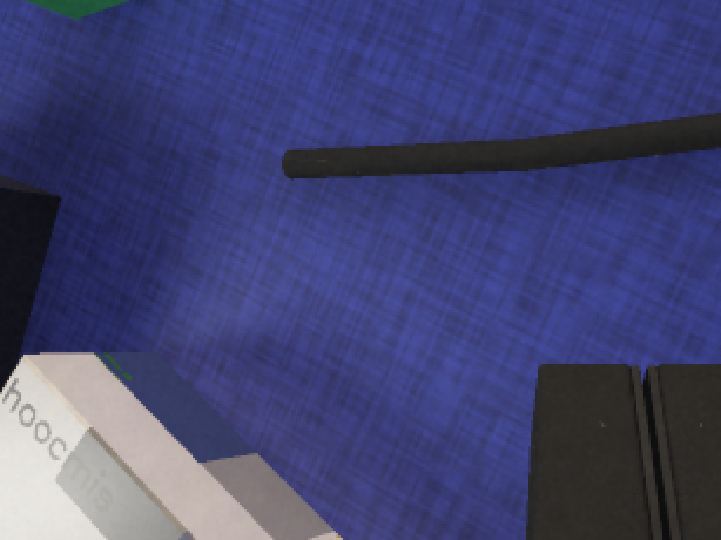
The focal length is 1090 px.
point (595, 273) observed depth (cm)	20
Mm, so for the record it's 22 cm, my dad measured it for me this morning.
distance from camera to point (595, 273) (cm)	22
